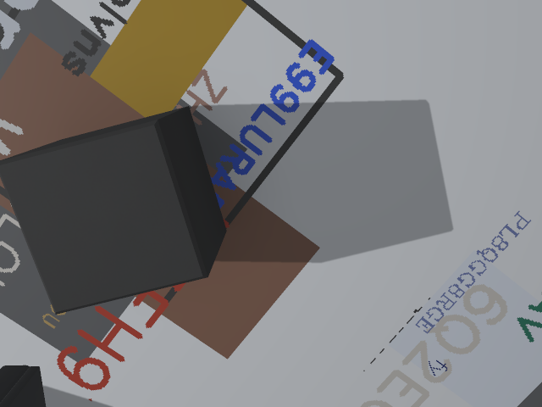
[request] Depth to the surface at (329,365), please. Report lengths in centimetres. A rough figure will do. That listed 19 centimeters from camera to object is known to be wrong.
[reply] around 29 centimeters
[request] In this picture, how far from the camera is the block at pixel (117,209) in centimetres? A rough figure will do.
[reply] around 21 centimeters
